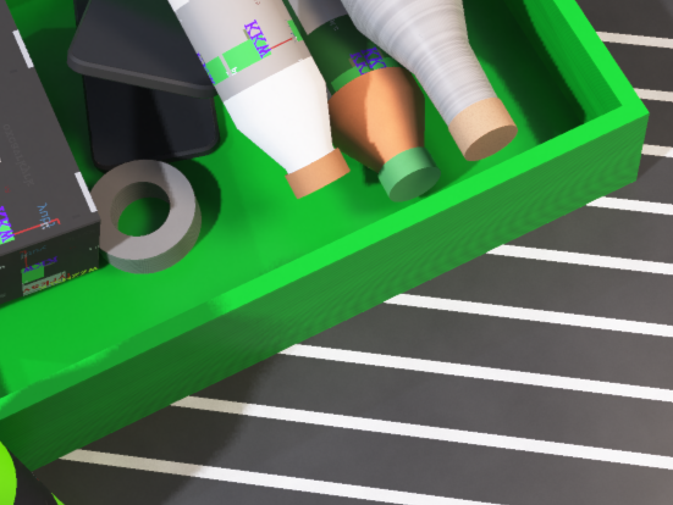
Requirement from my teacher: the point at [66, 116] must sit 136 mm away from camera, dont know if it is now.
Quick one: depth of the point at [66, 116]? About 845 mm.
